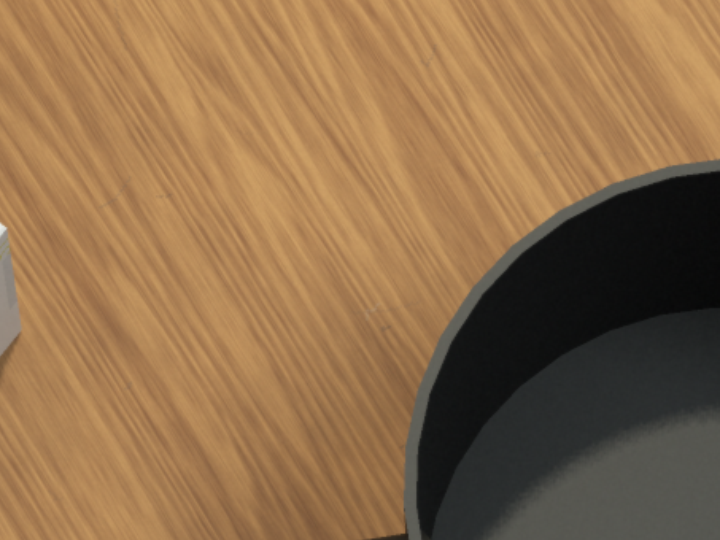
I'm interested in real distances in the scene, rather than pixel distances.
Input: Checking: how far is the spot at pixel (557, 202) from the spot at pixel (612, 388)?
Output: I get 0.05 m.
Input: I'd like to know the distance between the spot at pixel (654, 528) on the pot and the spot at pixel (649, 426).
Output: Straight line: 0.03 m.
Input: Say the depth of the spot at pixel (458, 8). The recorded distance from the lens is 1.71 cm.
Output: I think there's been a mix-up: it looks like 1.71 m, not 1.71 cm.
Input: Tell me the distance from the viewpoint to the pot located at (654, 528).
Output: Around 1.65 m.
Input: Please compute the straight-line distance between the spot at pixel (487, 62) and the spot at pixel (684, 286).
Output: Approximately 0.09 m.
